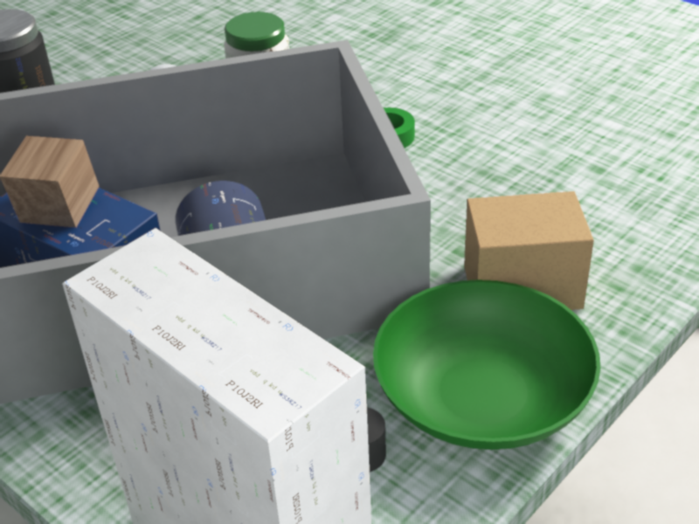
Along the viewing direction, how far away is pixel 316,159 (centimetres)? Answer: roughly 101.3 cm
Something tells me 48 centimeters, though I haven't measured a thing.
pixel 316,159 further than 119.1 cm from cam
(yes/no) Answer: no
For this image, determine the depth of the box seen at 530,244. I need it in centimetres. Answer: roughly 79 cm
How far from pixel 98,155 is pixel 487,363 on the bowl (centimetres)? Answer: roughly 41.7 cm
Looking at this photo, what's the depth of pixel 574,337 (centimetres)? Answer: roughly 77.1 cm
